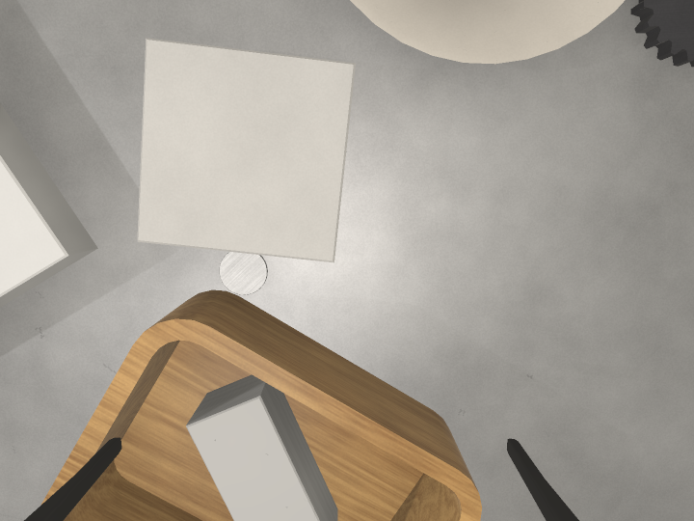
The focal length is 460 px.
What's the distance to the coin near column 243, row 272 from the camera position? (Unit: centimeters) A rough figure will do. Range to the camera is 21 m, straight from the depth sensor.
About 21cm, going by the photo. Is 21 m a typo?
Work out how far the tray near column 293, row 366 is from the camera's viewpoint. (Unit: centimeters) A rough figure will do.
Maybe 17cm.
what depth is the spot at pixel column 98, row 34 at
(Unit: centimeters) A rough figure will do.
Depth: 19cm.
